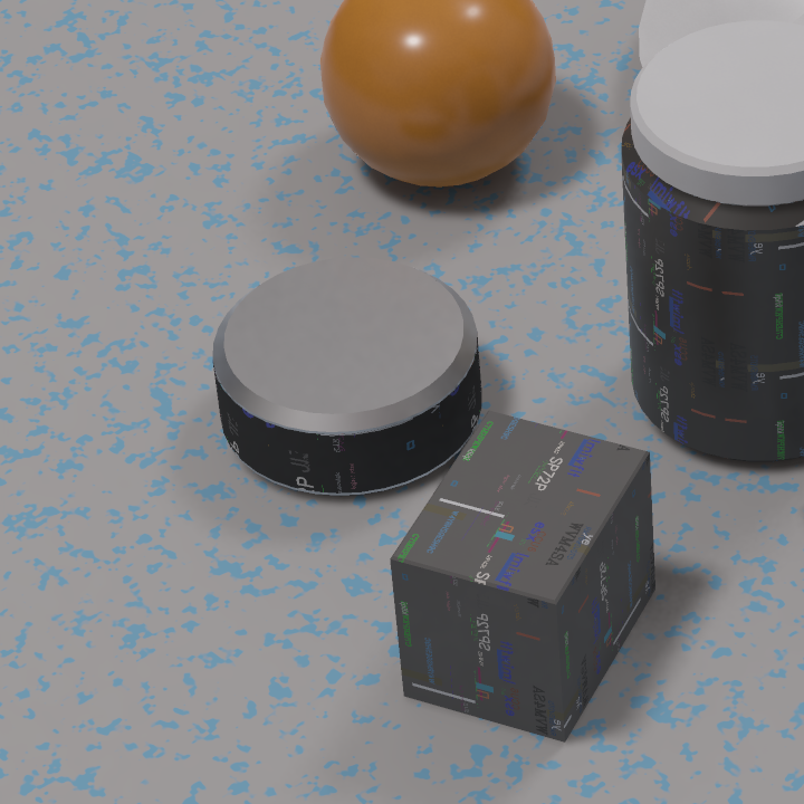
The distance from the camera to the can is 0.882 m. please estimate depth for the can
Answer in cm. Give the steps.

Depth = 88.2 cm (given)
No estimate is needed, so the answer is 88.2 cm.
